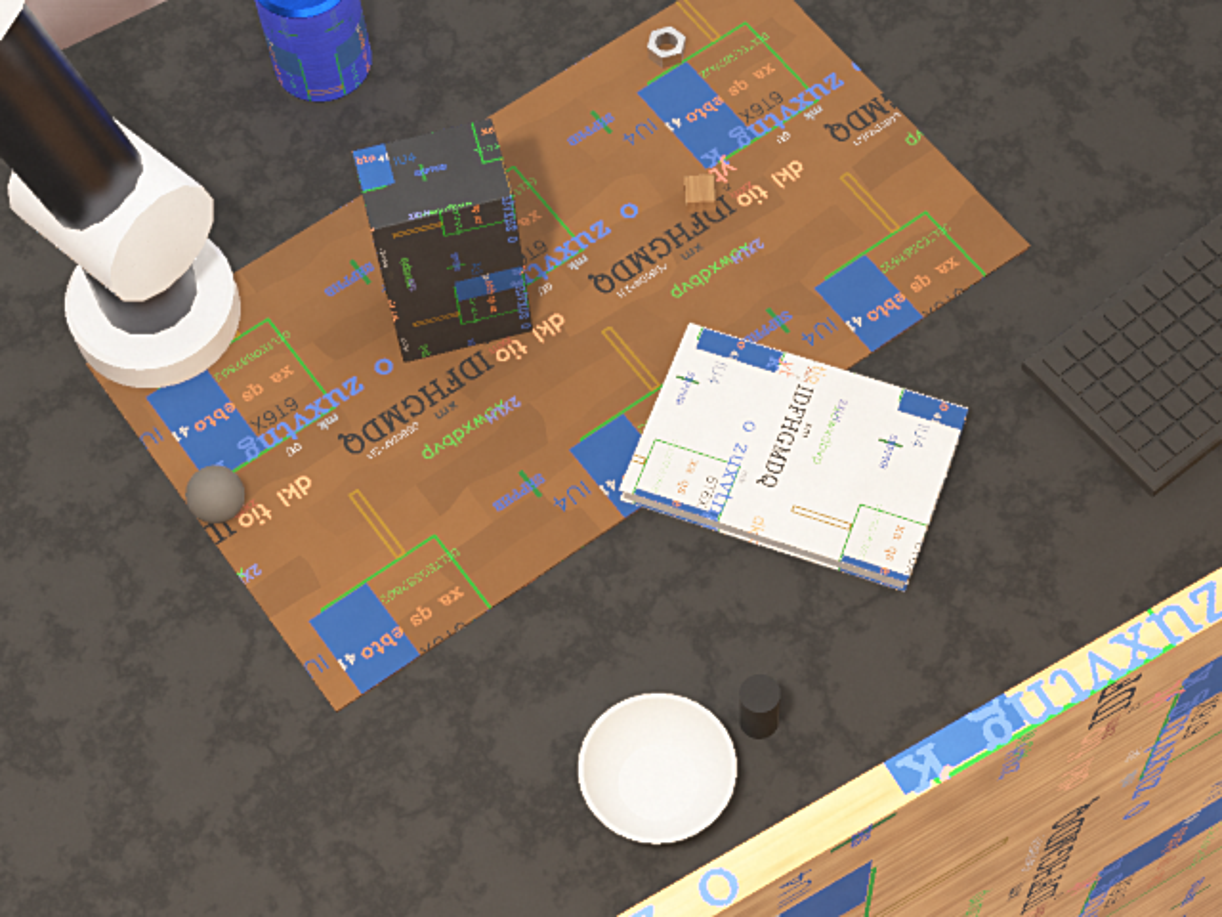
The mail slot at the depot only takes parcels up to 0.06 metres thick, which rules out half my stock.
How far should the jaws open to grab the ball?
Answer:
Approx. 0.04 metres.
